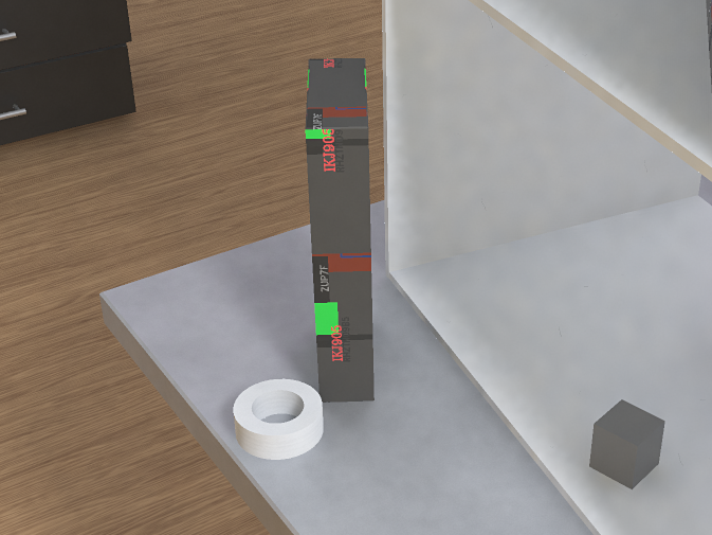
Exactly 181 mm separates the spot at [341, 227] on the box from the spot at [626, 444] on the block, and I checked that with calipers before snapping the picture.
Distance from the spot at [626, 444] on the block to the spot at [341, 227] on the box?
181 mm
